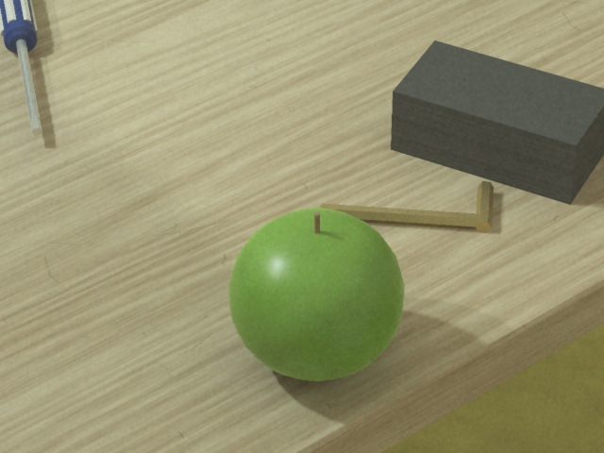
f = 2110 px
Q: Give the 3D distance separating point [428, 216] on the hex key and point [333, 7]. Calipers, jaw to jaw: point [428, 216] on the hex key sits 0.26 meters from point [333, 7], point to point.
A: 0.26 meters
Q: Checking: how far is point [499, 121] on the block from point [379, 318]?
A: around 0.219 meters
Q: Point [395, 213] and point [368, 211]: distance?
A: around 0.017 meters
